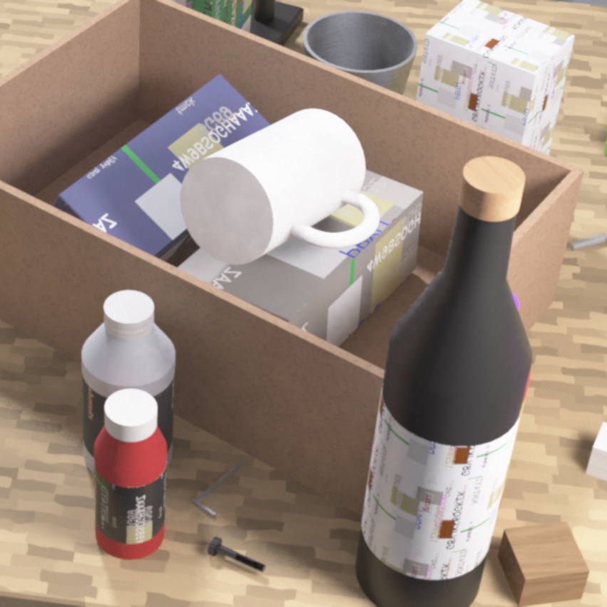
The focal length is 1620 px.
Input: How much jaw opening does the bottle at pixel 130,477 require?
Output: 42 millimetres
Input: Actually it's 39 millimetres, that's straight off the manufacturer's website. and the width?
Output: 39 millimetres
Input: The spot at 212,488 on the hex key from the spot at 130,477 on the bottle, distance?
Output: 98 millimetres
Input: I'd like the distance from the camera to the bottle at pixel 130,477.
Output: 881 millimetres
